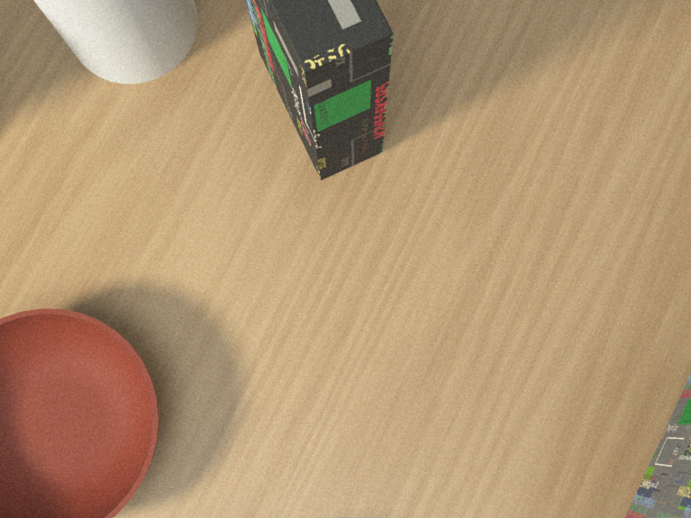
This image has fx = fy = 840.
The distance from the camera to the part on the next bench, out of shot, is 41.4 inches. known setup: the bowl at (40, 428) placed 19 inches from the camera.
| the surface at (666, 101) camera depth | 20.5 inches |
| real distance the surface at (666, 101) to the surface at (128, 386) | 14.4 inches |
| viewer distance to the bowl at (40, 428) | 19 inches |
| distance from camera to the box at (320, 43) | 14.1 inches |
